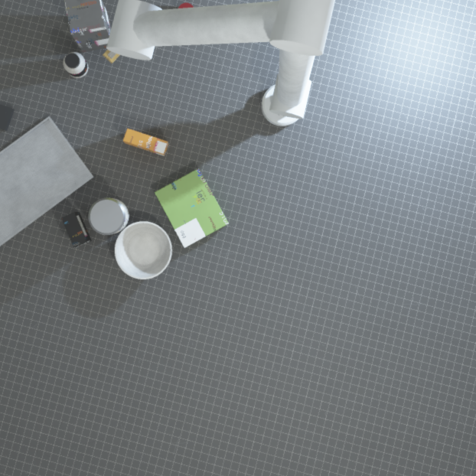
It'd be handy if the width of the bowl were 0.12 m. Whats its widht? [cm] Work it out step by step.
Distance from the camera ~ 182.2 cm
Opposite edges: (118, 263), (168, 237)
Size in pixels = sqrt((168 - 118)**2 + (263 - 237)**2) = 56 px
Focal length ~ 880 px
Physical size = distance from the camera * size in pixels / focal length = 182.2 * 56 / 880 = 11.6 cm
